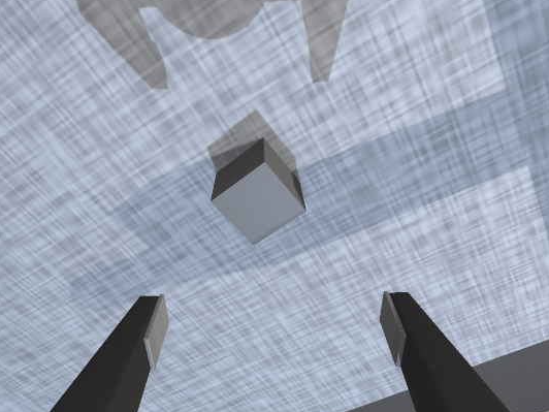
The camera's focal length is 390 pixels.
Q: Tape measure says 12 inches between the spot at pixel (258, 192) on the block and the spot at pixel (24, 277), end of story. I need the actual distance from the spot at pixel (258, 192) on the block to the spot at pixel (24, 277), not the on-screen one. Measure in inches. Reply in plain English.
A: The distance from the spot at pixel (258, 192) on the block to the spot at pixel (24, 277) is 12 inches.
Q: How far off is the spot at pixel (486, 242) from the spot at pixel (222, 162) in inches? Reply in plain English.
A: As the crow flies, the spot at pixel (222, 162) to the spot at pixel (486, 242) is 11.8 inches.
